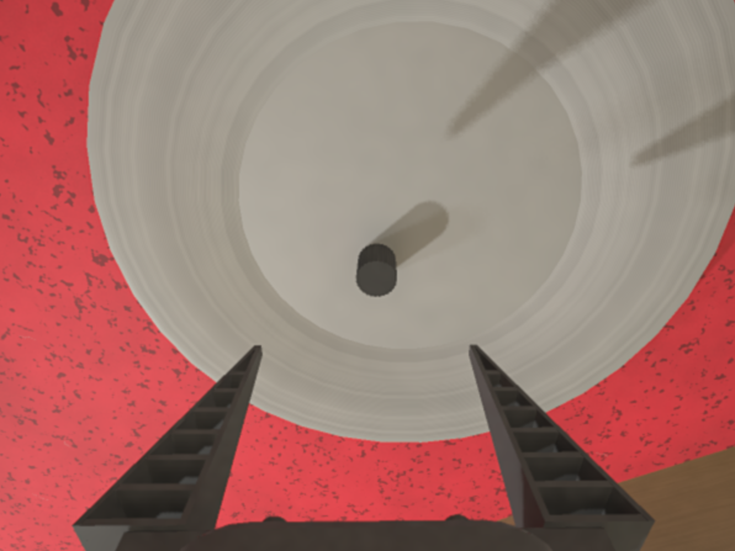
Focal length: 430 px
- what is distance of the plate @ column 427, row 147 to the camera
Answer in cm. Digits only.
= 17.2
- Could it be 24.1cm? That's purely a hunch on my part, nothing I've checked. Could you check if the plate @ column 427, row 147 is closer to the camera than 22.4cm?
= Yes.
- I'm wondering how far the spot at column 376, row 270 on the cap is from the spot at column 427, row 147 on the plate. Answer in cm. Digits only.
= 5.5
